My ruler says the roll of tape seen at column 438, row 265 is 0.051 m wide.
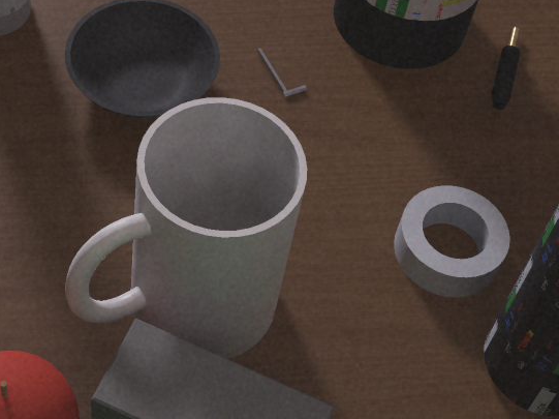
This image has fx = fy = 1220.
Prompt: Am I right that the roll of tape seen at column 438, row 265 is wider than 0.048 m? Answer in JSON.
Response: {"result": true}

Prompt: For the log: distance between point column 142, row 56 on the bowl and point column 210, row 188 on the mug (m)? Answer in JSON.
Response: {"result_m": 0.124}

